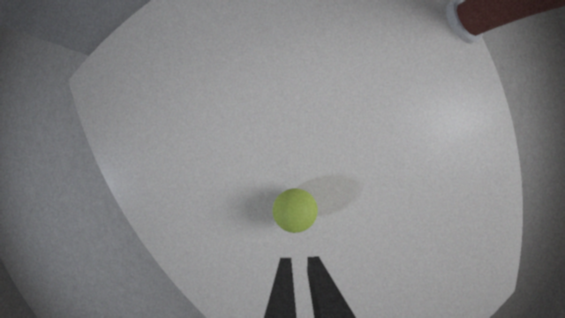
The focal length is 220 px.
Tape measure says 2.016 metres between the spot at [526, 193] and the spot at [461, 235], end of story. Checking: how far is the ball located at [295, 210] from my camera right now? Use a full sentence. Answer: The range from the camera to the ball located at [295, 210] is 0.245 metres.
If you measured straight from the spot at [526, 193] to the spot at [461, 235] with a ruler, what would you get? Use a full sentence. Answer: The straight-line distance between the spot at [526, 193] and the spot at [461, 235] is 2.016 metres.
